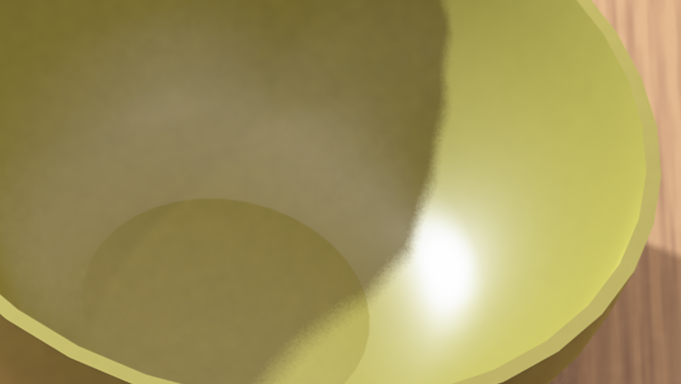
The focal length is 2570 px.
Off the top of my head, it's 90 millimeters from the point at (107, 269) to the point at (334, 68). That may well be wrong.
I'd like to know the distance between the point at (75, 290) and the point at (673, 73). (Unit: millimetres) 166 millimeters
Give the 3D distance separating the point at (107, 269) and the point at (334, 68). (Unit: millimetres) 69 millimeters
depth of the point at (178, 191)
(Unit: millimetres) 555 millimeters
